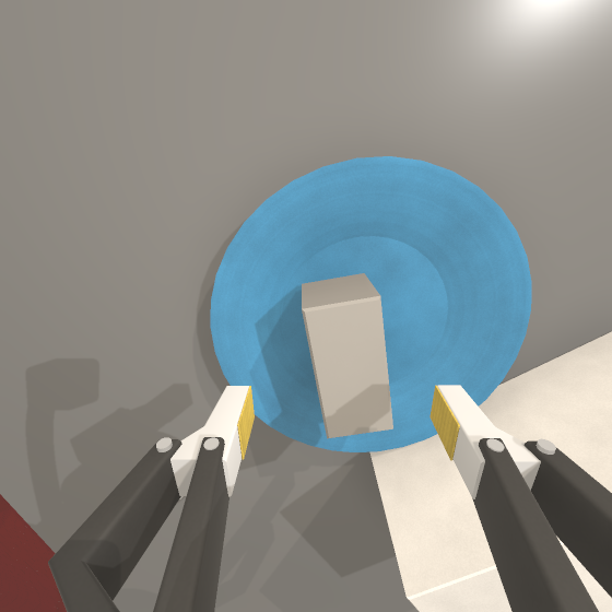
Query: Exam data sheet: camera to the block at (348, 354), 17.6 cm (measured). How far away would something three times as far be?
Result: Going by the figure you gave, it's 52.8 cm.
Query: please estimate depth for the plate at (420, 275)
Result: It's 21.5 cm away.
